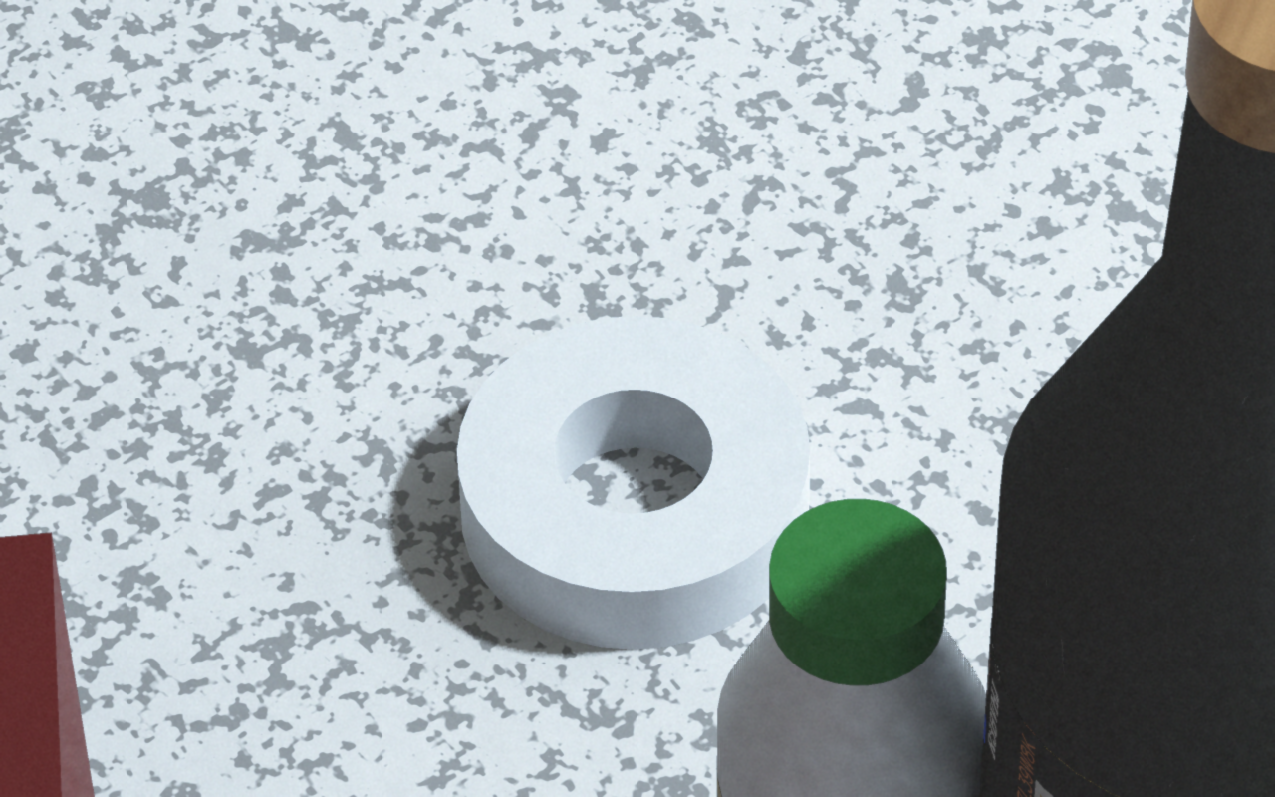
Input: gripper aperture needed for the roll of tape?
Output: My estimate is 7 centimeters.
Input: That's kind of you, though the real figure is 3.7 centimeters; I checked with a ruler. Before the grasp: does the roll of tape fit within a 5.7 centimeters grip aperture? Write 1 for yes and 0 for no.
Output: 1
